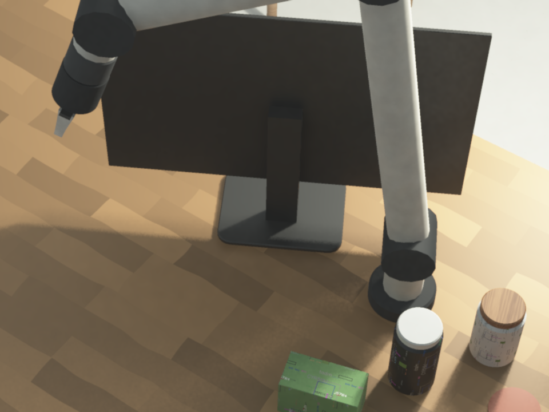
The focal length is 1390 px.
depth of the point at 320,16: 3.77 m
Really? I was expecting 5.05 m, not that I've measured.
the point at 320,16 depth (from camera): 3.77 m
